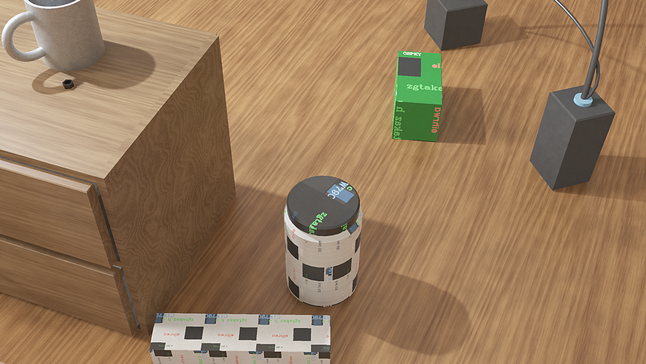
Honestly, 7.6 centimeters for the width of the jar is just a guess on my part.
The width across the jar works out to 8.4 centimeters.
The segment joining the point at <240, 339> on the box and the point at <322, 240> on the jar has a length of 14.3 centimeters.
